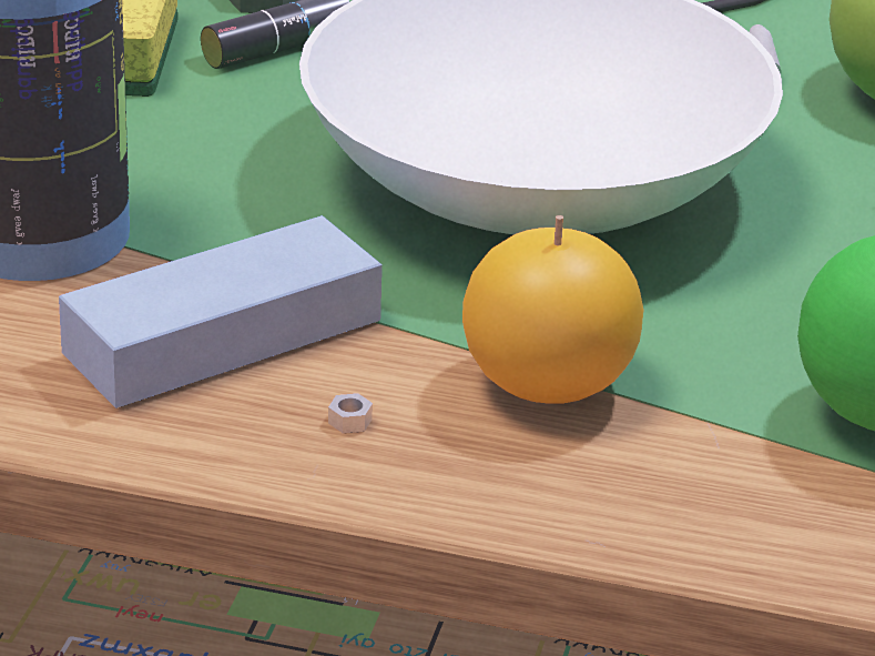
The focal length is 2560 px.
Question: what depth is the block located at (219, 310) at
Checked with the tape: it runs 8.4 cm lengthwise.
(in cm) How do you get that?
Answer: True size ≈ 8.4 cm (your figure)
Endpoints: (67, 358), (378, 262)
Size in pixels = √((378 - 67)² + (358 - 262)²) = 325 px
Distance from the camera = focal length · true size / size in pixels = 2560 · 8.4 / 325 = 66.2 cm
